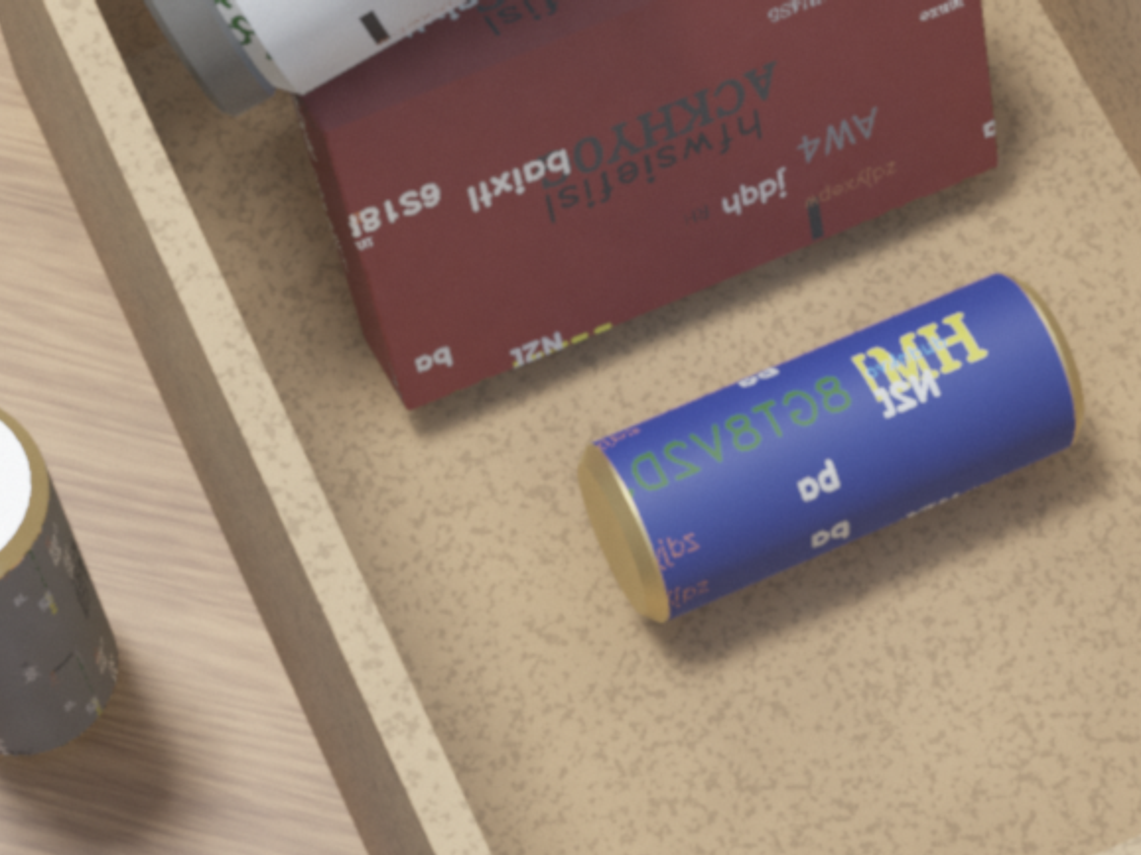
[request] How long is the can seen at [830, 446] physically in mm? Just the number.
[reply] 138
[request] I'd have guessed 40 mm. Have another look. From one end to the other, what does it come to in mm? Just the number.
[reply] 138
